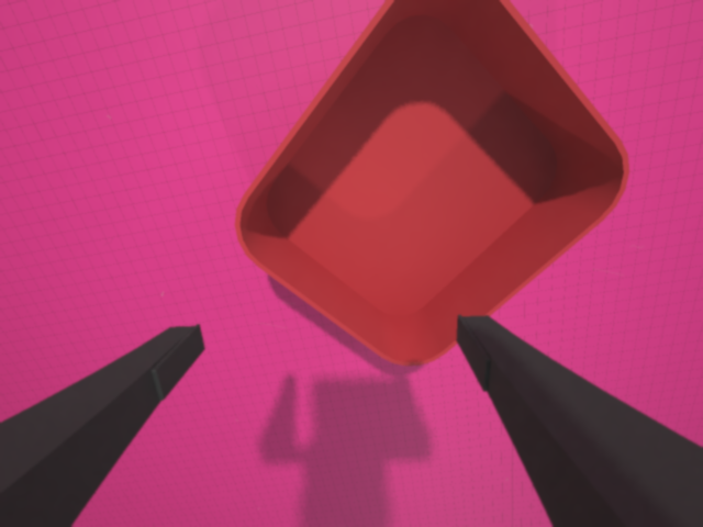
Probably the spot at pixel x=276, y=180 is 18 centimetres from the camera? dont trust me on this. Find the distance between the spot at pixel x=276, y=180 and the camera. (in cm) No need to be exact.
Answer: Roughly 21 centimetres
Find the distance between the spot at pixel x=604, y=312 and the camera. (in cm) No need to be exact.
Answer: Roughly 25 centimetres
